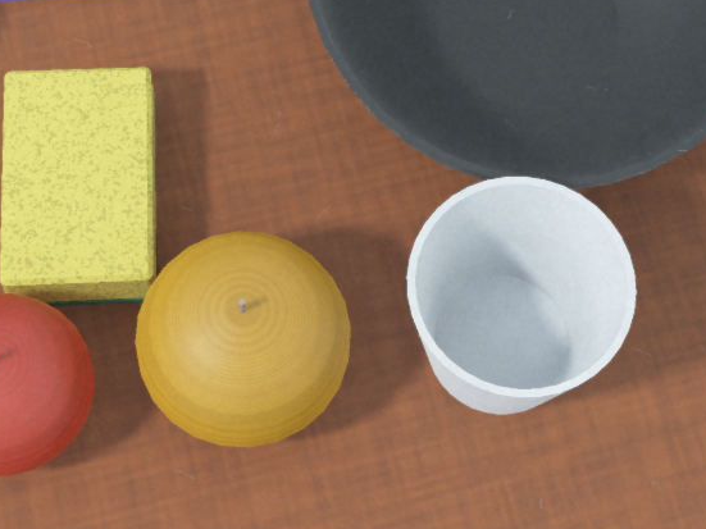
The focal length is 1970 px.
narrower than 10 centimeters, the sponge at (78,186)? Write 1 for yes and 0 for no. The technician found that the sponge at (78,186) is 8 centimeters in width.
1.
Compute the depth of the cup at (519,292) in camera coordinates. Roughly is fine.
It's 107 centimeters away.
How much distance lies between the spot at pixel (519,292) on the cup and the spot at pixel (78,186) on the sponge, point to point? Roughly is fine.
Straight line: 24 centimeters.
